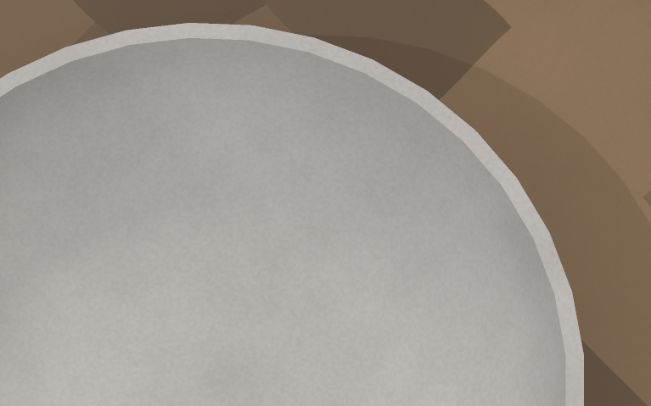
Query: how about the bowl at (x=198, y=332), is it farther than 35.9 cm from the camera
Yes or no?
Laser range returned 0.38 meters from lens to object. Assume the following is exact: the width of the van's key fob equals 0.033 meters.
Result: Yes
